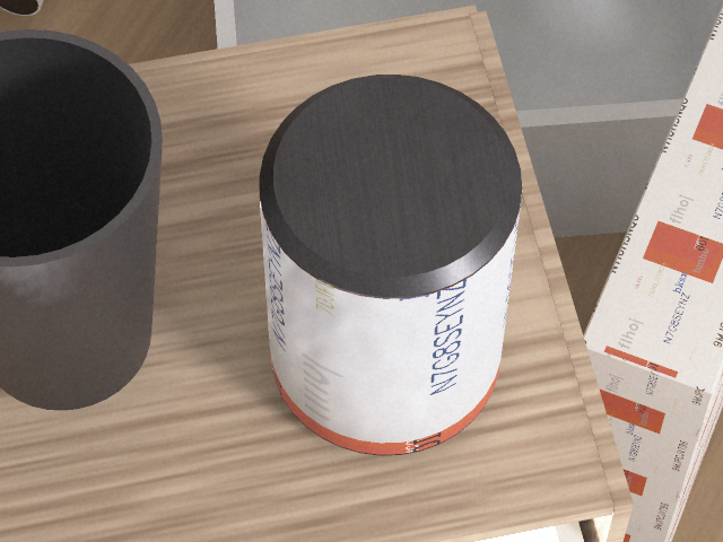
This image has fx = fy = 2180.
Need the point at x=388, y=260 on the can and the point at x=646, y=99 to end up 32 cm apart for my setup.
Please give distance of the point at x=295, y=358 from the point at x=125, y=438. roughly 7.1 cm
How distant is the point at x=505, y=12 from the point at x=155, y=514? About 73.4 cm, straight-line.
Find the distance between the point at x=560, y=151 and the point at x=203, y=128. Around 47.8 cm, point to point.
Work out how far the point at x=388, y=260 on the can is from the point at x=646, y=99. The distance is about 75.3 cm.
